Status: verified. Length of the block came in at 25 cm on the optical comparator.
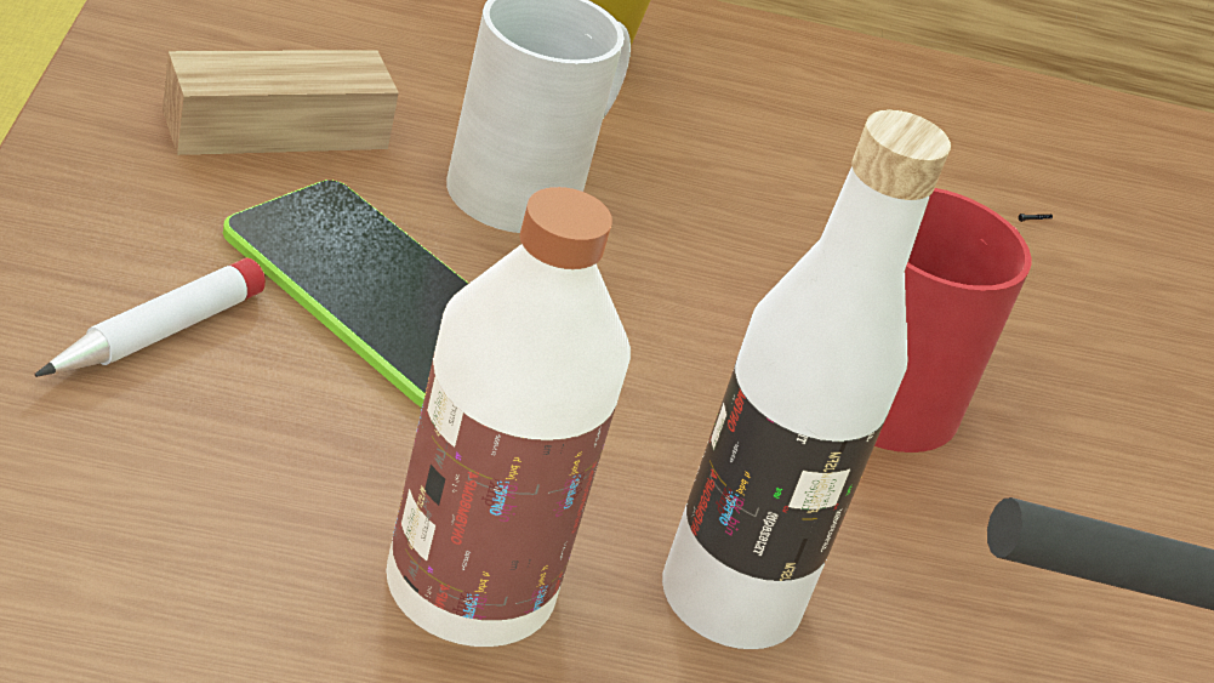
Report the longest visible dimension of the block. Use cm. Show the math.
Physical size = 25.0 cm (as stated)
So the length is 25.0 cm.
